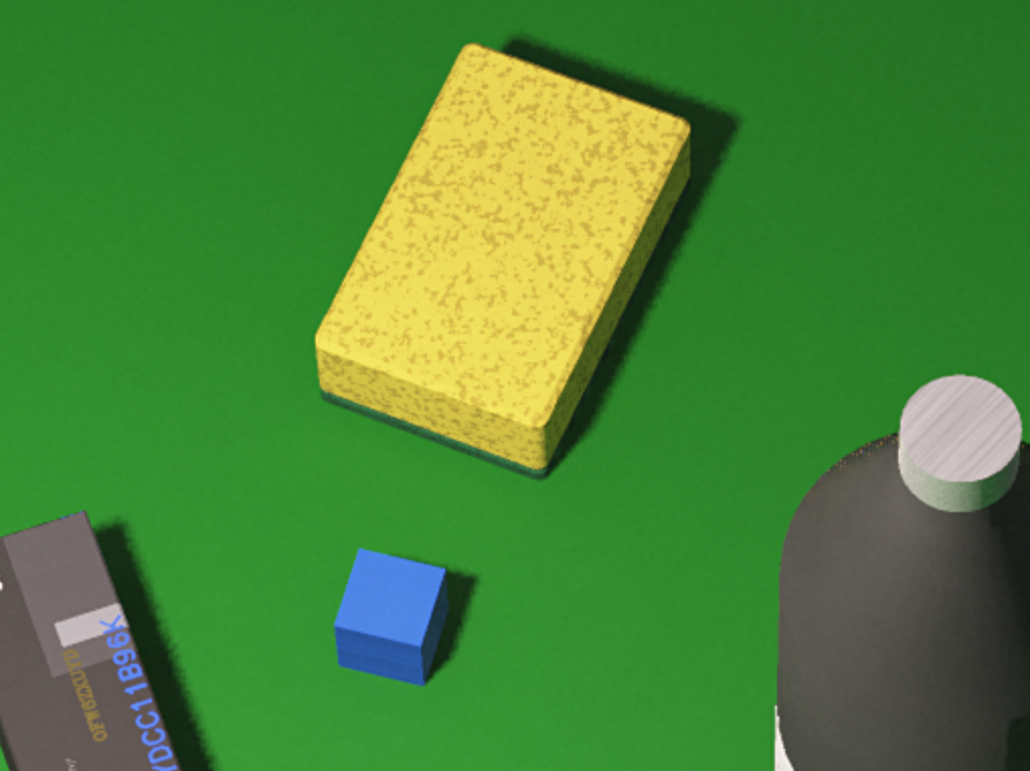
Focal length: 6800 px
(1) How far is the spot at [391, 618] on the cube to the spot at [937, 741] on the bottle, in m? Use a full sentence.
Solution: The spot at [391, 618] on the cube and the spot at [937, 741] on the bottle are 0.28 meters apart.
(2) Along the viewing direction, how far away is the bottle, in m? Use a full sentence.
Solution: The z-distance from the camera to the bottle is 1.74 meters.
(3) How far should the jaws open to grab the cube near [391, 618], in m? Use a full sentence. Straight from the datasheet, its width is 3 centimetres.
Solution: The cube near [391, 618] measures 0.03 meters across.
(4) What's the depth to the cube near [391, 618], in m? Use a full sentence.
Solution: Measured from the camera, the cube near [391, 618] is 2.05 meters away.
